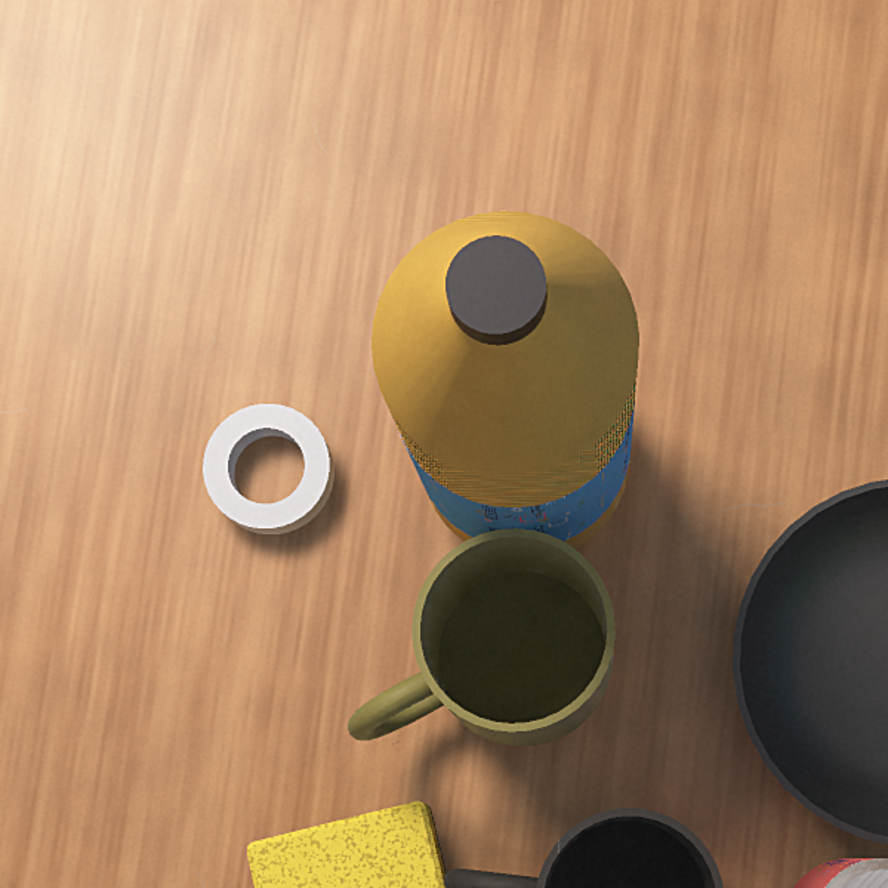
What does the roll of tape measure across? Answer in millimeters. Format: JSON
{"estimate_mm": 55}
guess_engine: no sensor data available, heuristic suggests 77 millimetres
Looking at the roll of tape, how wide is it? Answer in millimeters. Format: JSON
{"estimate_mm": 55}
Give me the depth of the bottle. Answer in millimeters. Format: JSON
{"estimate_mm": 747}
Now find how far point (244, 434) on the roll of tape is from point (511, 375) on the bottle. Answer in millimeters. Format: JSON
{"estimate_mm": 285}
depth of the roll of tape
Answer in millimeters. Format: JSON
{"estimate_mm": 1006}
